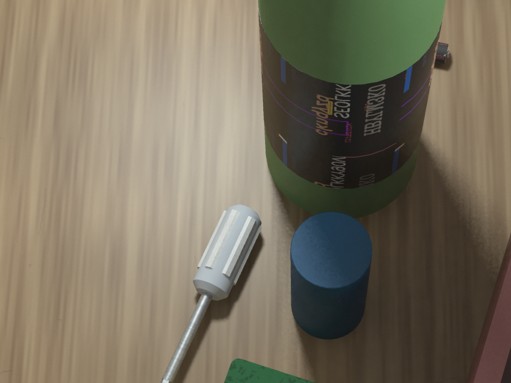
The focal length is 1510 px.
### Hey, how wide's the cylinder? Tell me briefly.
That'd be about 0.034 m.

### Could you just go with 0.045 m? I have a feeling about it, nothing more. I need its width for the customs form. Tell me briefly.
My estimate is 0.034 m.

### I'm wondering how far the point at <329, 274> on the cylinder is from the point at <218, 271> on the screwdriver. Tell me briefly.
0.081 m or so.

